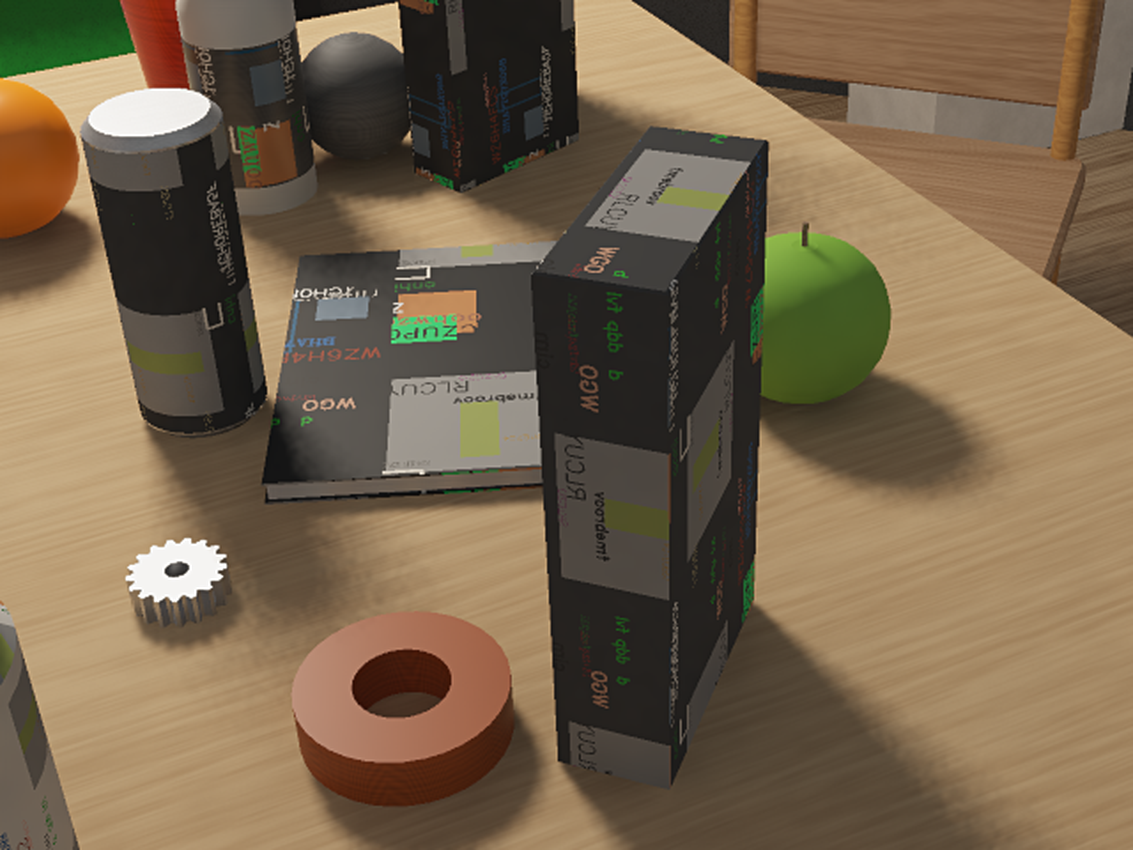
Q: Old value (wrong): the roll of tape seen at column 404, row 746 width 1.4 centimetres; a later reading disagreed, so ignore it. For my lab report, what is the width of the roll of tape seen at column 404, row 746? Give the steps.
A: Distance from the camera ≈ 52.4 cm
Endpoints: (295, 717), (512, 699)
Size in the image = sqrt((512 - 295)^2 + (717 - 699)^2) = 218 px
Focal length ≈ 1670 px
Real size = distance from the camera * size in the image / focal length = 52.4 * 218 / 1670 = 6.8 cm
